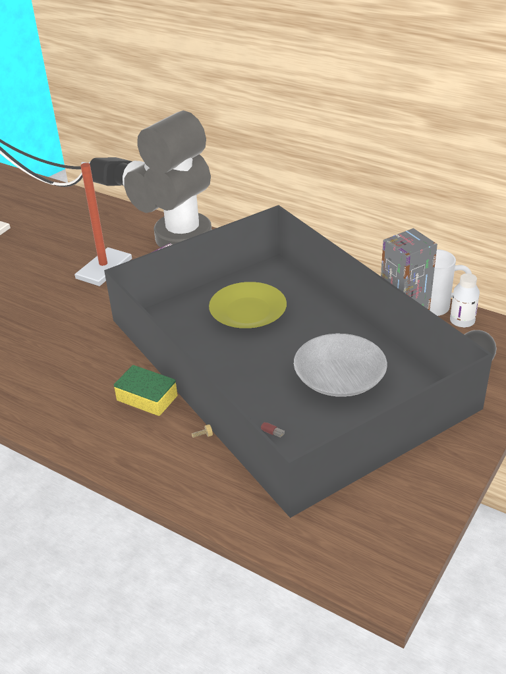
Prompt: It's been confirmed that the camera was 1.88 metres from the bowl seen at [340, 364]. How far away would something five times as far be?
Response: Going by the figure you gave, it's 9.4 metres.

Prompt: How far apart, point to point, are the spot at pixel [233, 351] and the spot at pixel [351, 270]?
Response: Straight line: 0.34 metres.

